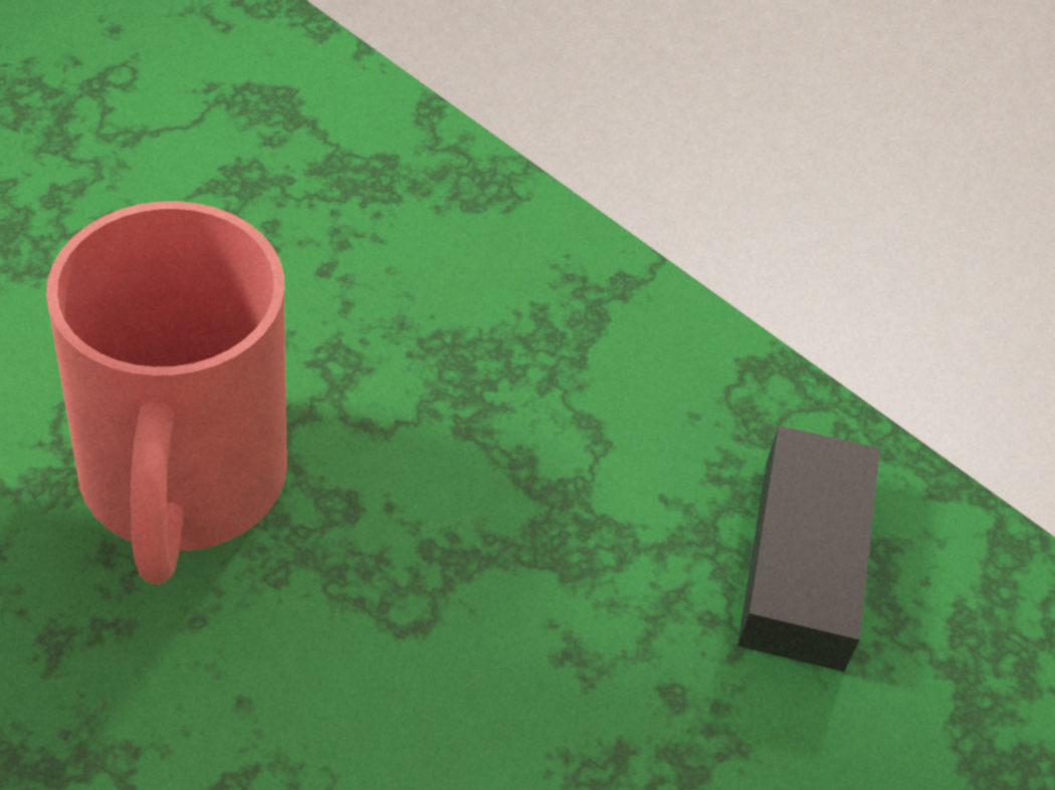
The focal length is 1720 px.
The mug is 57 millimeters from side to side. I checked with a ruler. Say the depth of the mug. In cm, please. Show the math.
Physical size ≈ 5.7 cm (as stated)
Edge pixels: (67, 408), (285, 370)
Size in the image = √((285 − 67)² + (408 − 370)²) = 221 px
Distance = focal length × physical size / size in the image = 1720 × 5.7 / 221 = 44.4 cm
